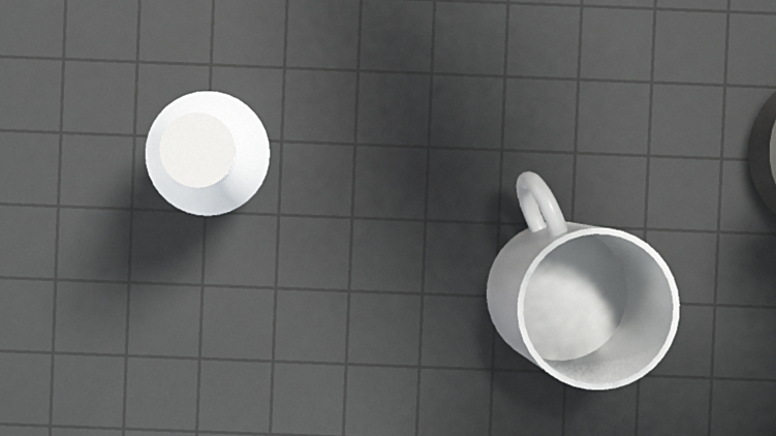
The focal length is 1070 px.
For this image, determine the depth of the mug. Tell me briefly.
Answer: The mug sits about 65.6cm away.
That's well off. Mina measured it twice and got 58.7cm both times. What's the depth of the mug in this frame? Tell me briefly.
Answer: Depth: 58.7cm.
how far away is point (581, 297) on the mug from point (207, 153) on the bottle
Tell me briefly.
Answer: 29.2cm
